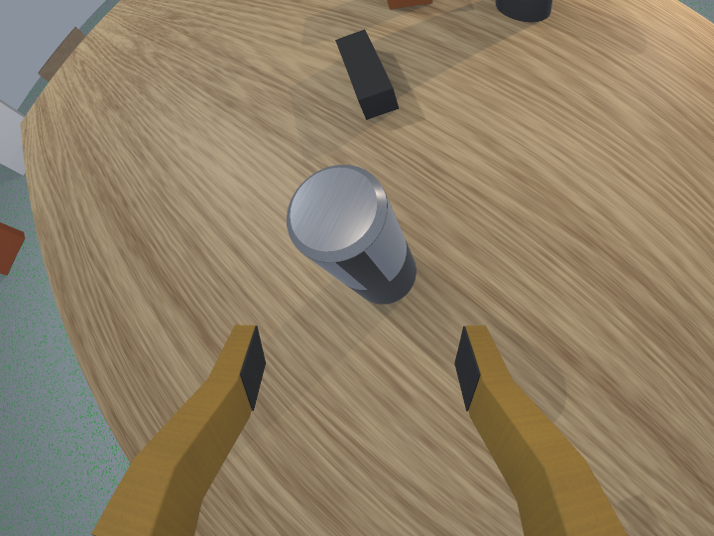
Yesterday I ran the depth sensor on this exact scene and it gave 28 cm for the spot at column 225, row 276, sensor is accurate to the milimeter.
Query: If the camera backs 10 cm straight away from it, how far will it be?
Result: It works out to 38 cm.
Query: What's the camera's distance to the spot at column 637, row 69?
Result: Depth: 22.9 cm.
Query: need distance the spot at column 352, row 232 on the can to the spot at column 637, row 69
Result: It comes to 31.9 cm.
